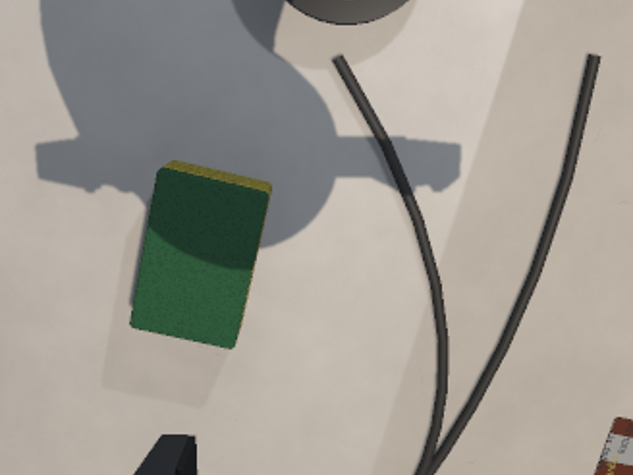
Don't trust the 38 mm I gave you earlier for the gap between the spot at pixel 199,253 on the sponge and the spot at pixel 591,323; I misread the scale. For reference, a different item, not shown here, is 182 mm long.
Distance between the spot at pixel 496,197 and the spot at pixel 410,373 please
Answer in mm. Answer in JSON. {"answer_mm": 122}
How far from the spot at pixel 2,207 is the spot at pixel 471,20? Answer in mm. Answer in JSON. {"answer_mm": 289}
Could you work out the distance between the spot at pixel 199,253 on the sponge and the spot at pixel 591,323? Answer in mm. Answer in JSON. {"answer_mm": 243}
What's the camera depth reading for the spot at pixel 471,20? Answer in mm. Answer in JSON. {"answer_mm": 394}
